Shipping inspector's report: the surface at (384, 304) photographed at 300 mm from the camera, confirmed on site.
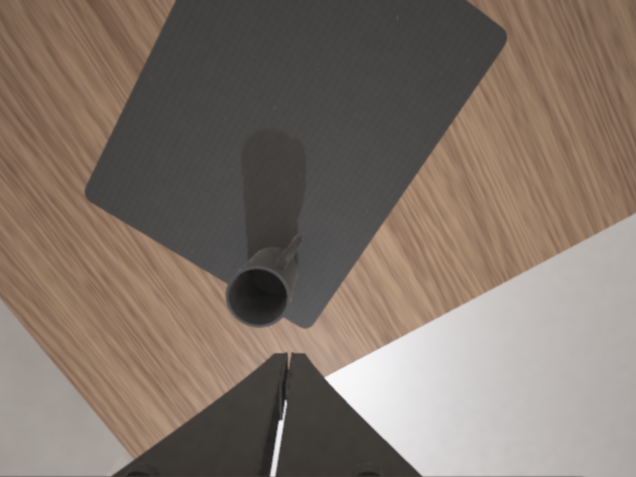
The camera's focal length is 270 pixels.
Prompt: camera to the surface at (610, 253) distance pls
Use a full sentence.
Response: The surface at (610, 253) has a depth from the camera of 962 mm.

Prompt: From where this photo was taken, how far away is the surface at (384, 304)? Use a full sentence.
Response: The distance from the camera to the surface at (384, 304) is 300 mm.

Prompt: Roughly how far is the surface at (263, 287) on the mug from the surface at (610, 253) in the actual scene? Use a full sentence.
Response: Going straight from the surface at (263, 287) on the mug to the surface at (610, 253) covers 1279 mm.

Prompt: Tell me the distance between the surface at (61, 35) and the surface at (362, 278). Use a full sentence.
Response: The distance from the surface at (61, 35) to the surface at (362, 278) is 375 mm.

